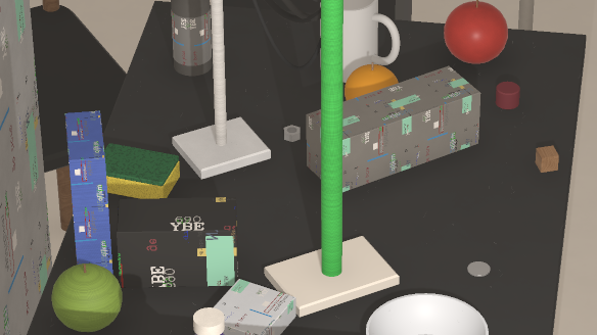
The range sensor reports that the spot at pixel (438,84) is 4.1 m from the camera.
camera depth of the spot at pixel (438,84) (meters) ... 4.1
